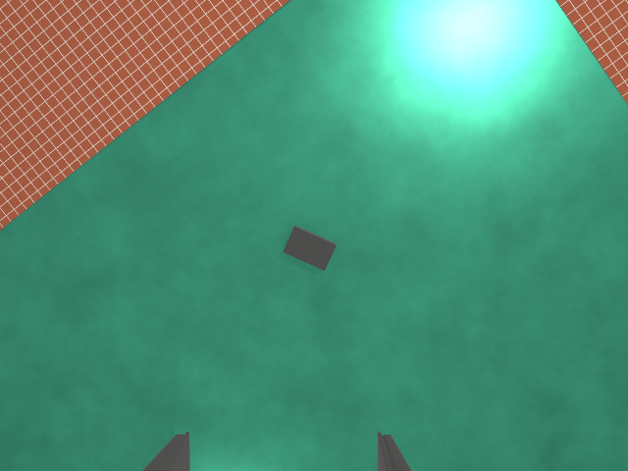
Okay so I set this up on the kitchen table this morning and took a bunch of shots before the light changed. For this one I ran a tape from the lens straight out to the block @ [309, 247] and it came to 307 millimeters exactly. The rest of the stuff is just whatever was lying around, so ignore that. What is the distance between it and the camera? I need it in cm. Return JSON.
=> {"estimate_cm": 30.7}
